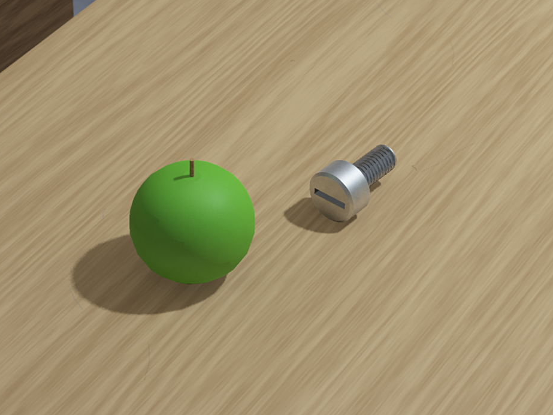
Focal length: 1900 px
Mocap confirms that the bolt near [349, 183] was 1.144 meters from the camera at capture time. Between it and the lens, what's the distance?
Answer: 1.144 meters.
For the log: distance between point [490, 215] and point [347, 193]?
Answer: 0.096 meters.
